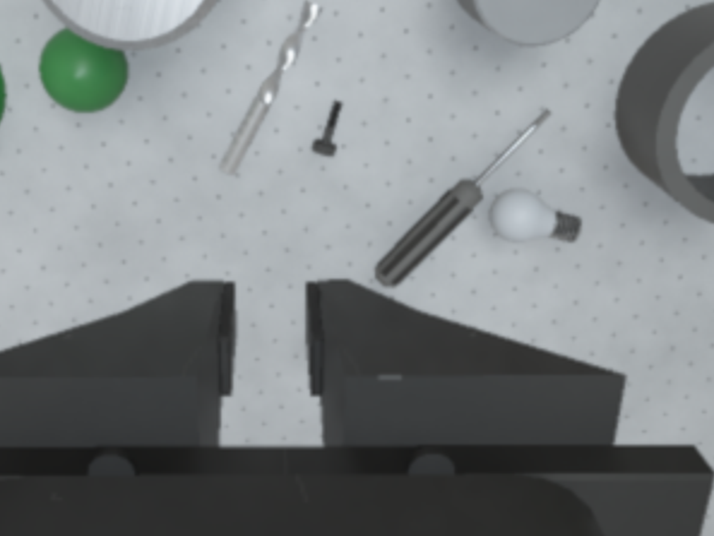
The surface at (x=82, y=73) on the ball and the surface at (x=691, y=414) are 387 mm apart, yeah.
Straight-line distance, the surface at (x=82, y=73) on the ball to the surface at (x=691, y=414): 387 mm.
